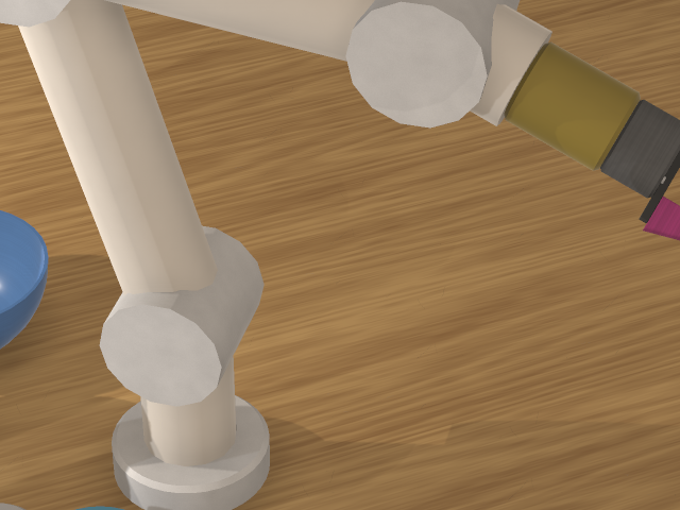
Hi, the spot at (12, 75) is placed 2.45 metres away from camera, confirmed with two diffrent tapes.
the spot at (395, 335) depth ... 2.06 metres
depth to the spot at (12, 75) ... 2.45 metres
